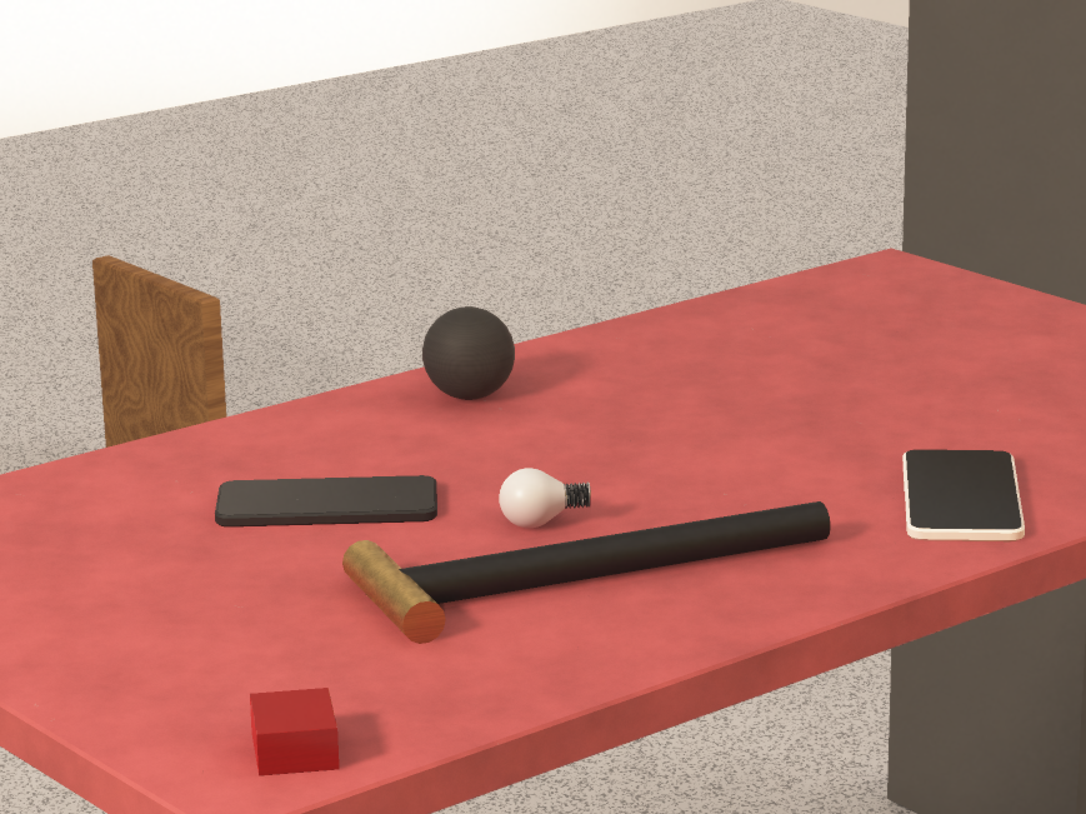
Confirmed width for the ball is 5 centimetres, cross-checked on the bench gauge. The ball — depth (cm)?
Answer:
173 cm
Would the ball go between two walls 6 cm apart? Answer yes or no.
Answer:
yes
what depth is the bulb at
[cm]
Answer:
156 cm
